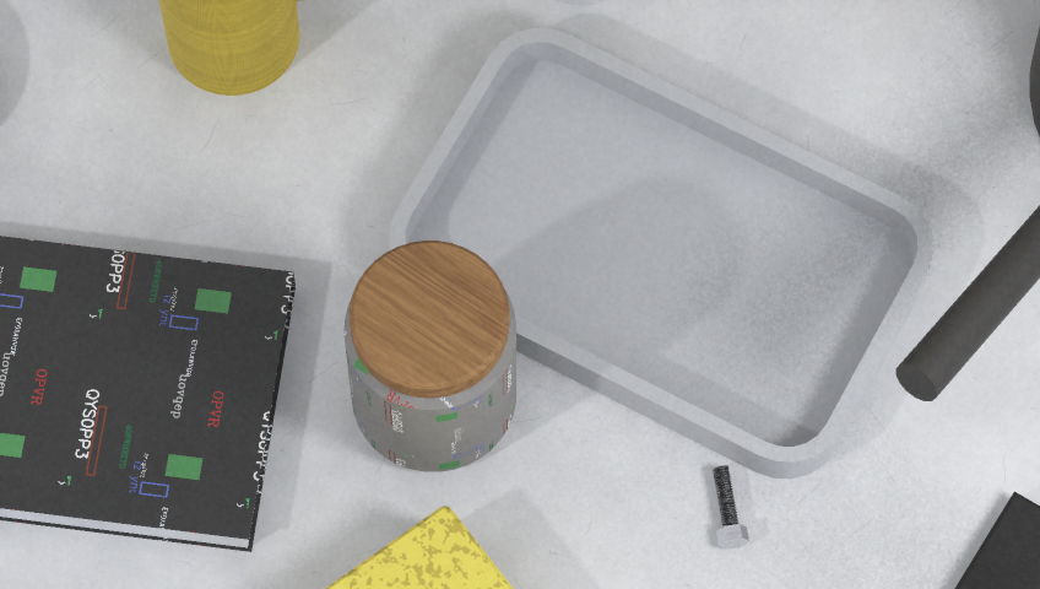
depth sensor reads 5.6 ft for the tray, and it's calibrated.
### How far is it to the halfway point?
2.8 ft

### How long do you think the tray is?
0.7 ft

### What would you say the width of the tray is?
0.5 ft

